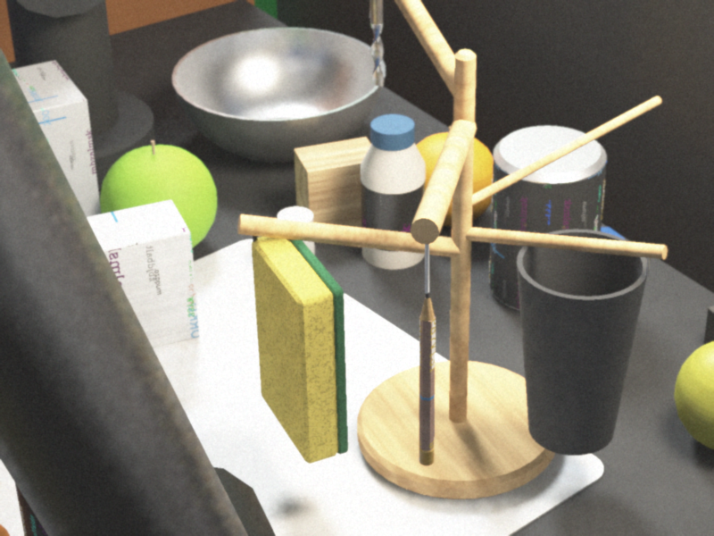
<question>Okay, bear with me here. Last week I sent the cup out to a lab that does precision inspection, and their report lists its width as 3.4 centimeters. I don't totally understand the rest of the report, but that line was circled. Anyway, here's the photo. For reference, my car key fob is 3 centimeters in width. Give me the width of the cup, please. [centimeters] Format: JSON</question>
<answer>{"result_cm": 3.4}</answer>
